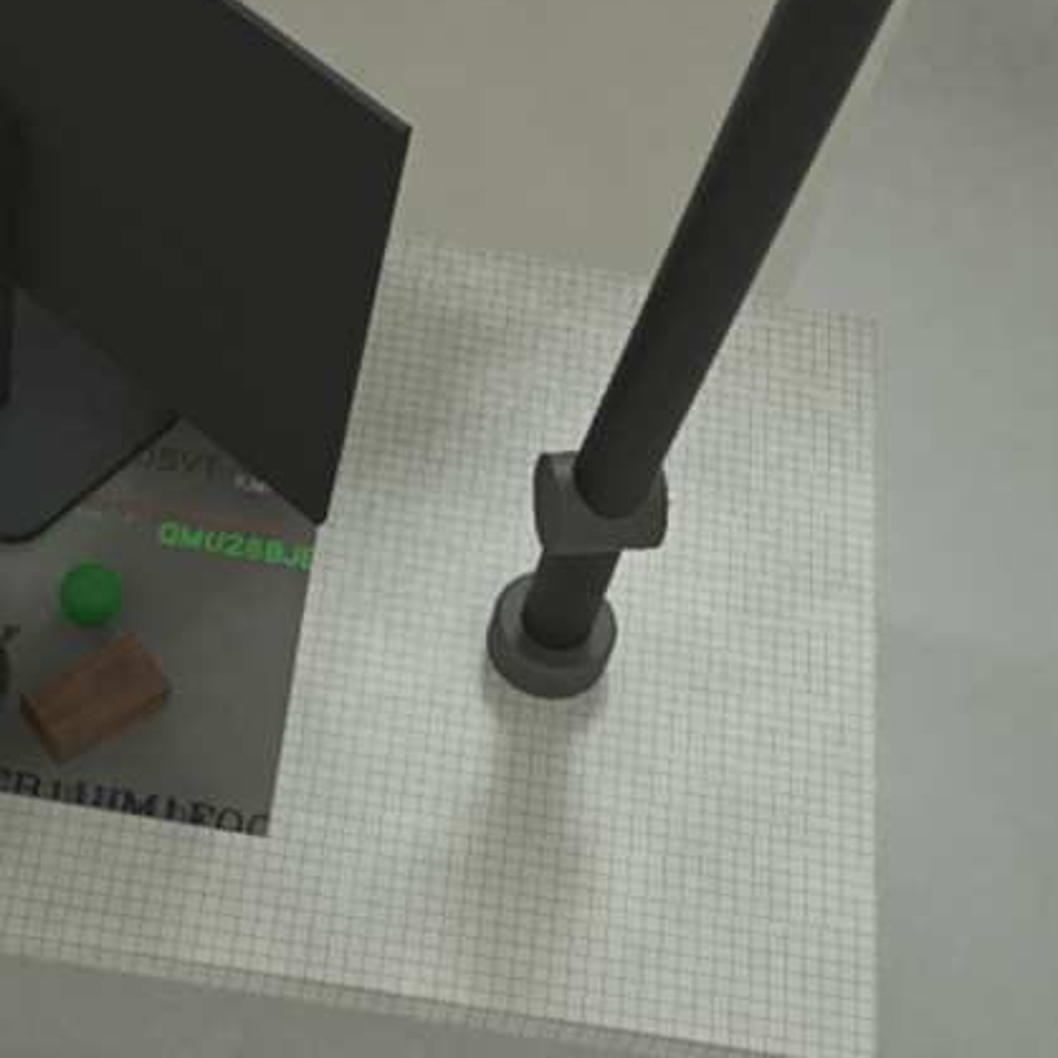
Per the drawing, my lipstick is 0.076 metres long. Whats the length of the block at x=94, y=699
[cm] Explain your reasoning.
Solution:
Depth ≈ 157.8 cm
Endpoints: (34, 732), (155, 665)
Size in pixels = sqrt((155 - 34)^2 + (732 - 665)^2) = 138 px
Focal length ≈ 2650 px
True size = depth * size in pixels / focal length = 157.8 * 138 / 2650 = 8.2 cm
